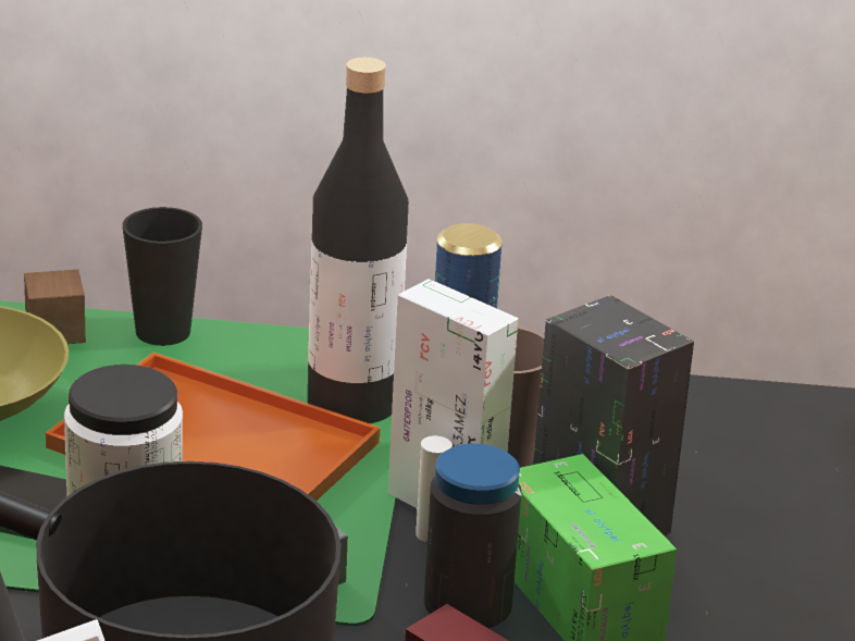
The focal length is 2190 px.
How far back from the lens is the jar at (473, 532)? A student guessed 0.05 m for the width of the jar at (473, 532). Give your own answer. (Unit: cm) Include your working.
True size: about 6.1 cm
Edges: (428, 530), (516, 538)
Size in pixels = sqrt((516 - 428)^2 + (538 - 530)^2) = 88 px
Distance = focal length * true size / size in pixels = 2190 * 6.1 / 88 = 151.8 cm
